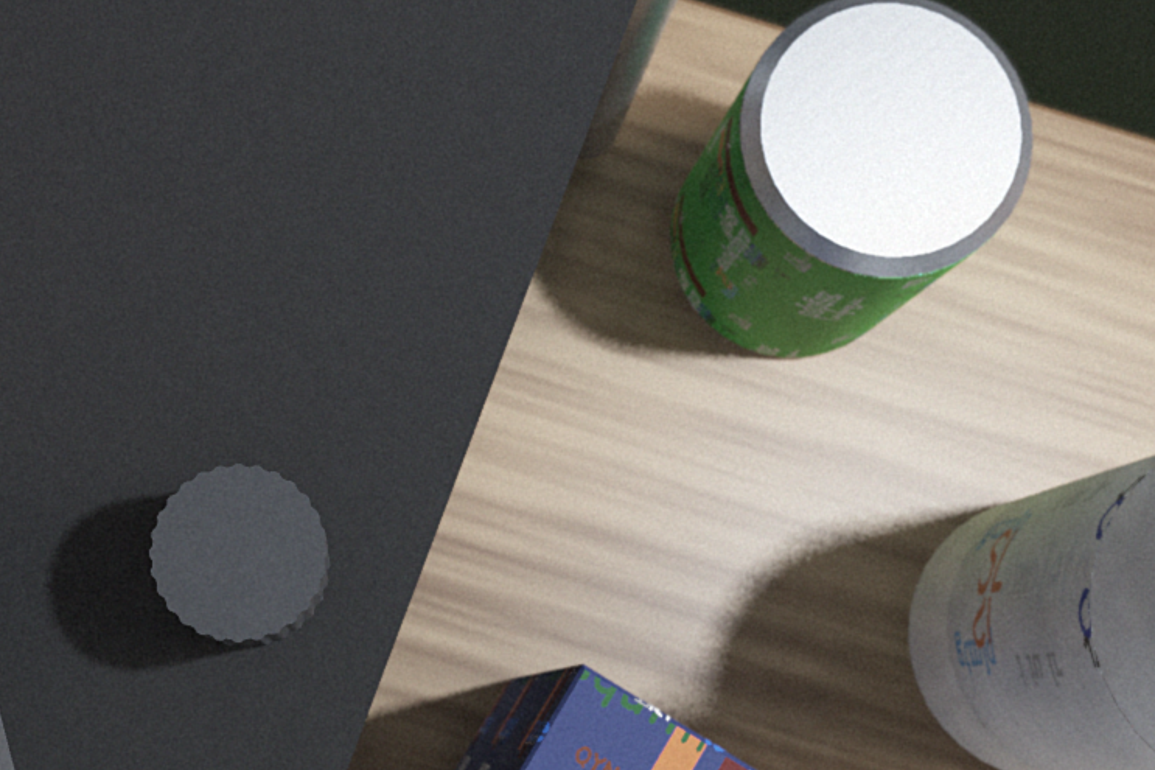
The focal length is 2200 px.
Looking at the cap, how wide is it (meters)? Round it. 0.02 m
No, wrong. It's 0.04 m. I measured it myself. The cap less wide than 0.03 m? no
